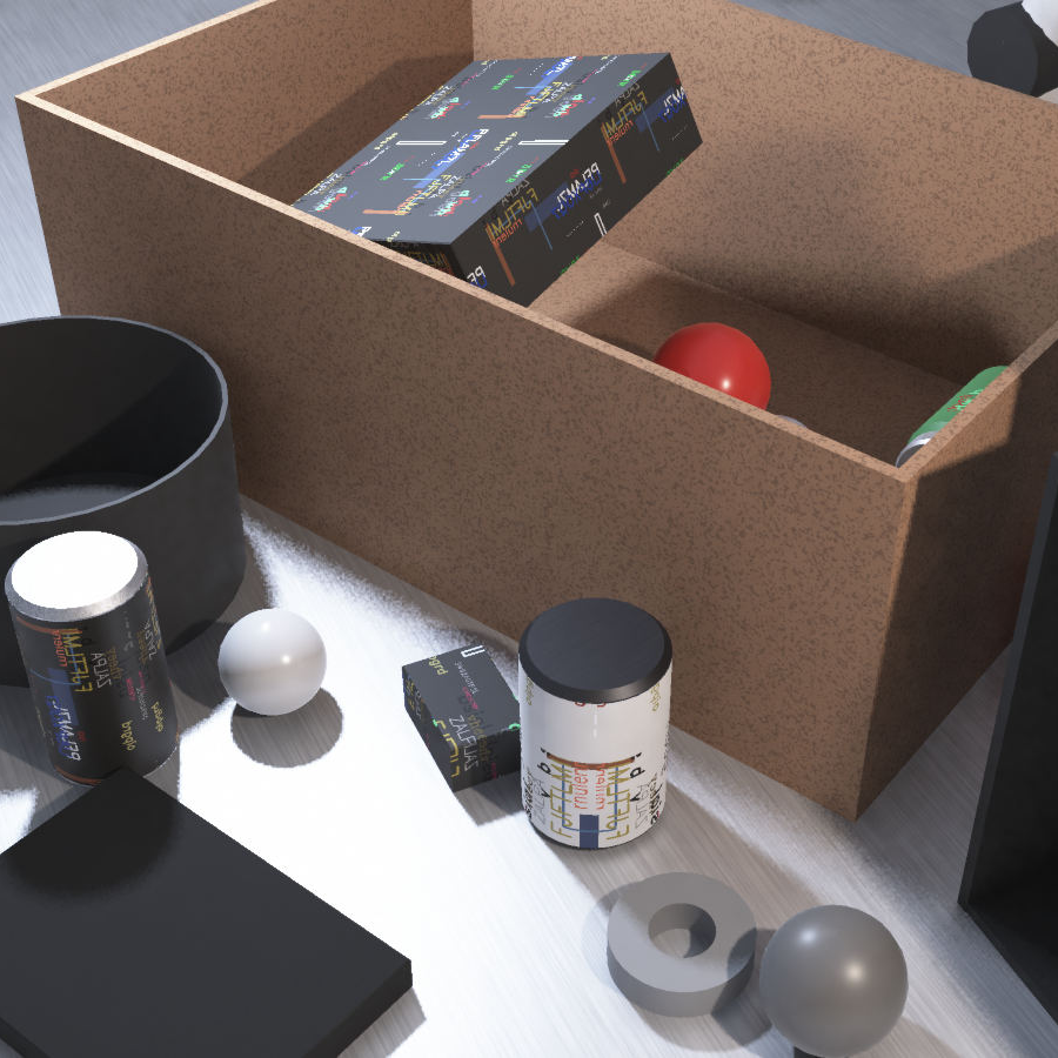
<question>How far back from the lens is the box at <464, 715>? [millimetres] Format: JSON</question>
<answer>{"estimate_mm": 904}</answer>
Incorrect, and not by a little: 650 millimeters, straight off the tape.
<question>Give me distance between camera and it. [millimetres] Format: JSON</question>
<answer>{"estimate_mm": 650}</answer>
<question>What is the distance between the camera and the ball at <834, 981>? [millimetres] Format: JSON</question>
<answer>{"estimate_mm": 540}</answer>
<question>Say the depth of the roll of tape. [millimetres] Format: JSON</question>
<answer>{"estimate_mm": 574}</answer>
